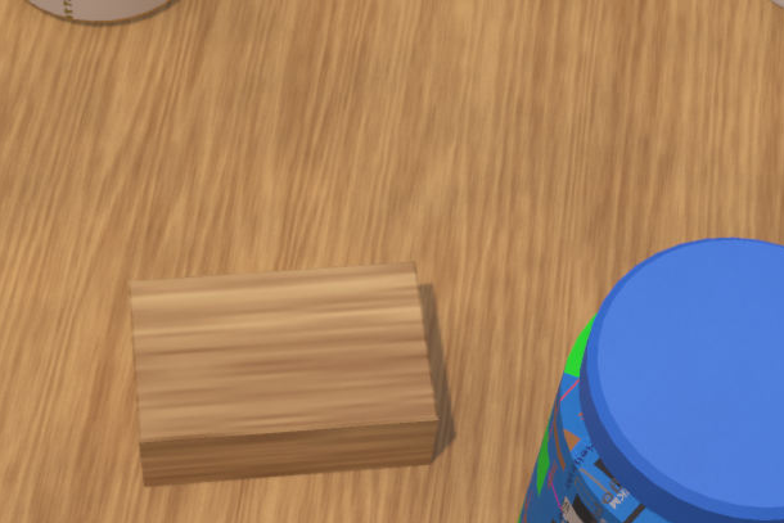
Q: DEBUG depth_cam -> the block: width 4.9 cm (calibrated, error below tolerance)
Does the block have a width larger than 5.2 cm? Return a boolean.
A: false
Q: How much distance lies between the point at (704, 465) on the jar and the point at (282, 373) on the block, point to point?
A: 12.5 cm
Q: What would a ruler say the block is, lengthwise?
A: 6.9 cm
